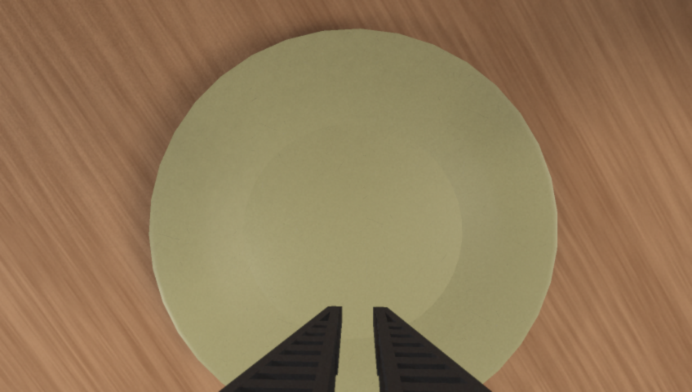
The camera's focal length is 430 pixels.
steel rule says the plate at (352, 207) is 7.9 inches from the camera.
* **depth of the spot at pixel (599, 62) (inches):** 7.7
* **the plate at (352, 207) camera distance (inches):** 7.9
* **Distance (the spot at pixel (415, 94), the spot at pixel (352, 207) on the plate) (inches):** 2.3
